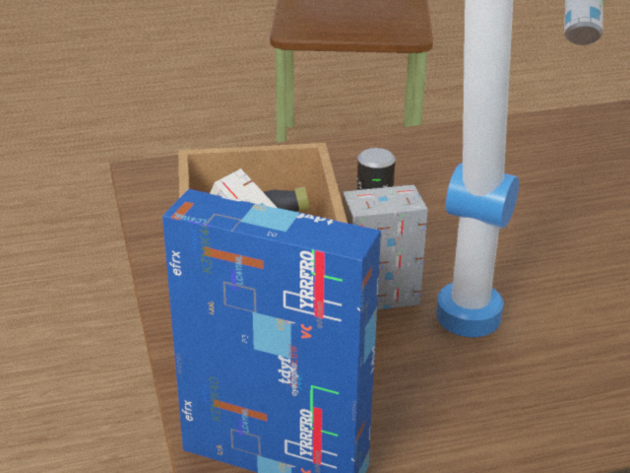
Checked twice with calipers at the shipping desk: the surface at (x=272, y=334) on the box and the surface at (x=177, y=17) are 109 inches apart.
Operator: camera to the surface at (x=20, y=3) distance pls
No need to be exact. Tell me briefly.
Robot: That's 140 inches.
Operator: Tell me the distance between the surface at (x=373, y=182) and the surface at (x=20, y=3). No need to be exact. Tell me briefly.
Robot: 106 inches
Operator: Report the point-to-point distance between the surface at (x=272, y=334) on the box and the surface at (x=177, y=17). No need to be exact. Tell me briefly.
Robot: Straight line: 109 inches.
